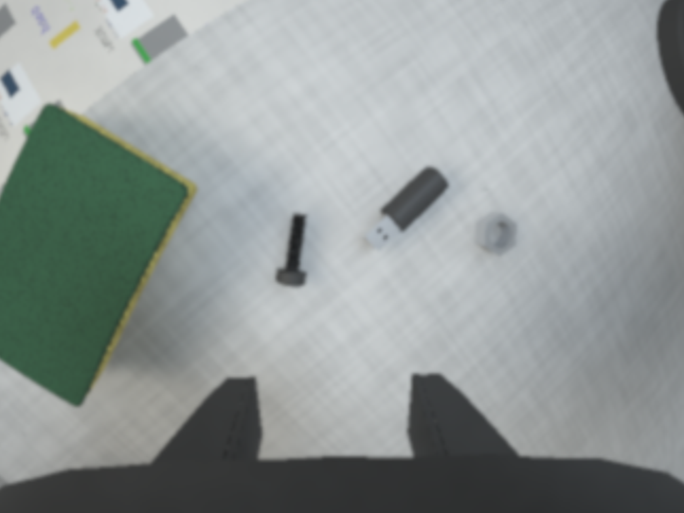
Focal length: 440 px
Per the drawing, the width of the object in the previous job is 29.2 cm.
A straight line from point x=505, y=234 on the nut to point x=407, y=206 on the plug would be 5.3 cm long.
